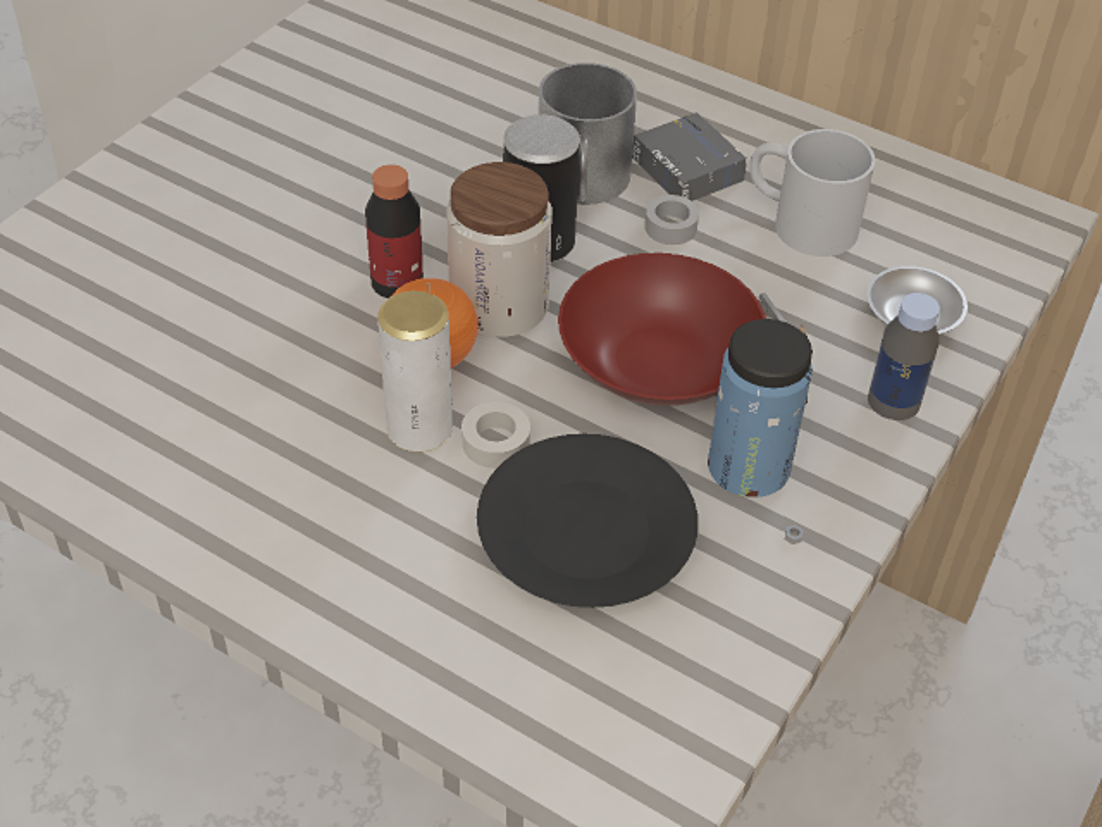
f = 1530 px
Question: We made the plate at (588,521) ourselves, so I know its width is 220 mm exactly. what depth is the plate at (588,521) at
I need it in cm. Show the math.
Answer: Real size = 22.0 cm (as stated)
Endpoints: (477, 521), (698, 521)
Size in the image = 698 - 477 = 221 px
Distance = focal length * real size / size in the image = 1530 * 22.0 / 221 = 152.3 cm
